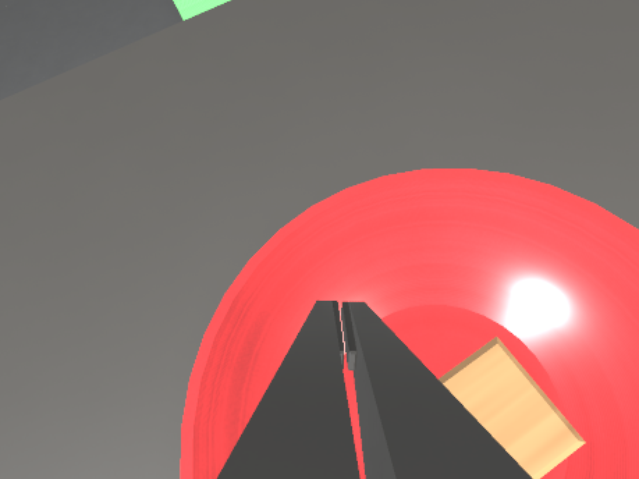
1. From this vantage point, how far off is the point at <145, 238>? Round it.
17 cm
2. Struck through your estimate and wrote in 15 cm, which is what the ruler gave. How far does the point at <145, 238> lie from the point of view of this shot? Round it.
15 cm
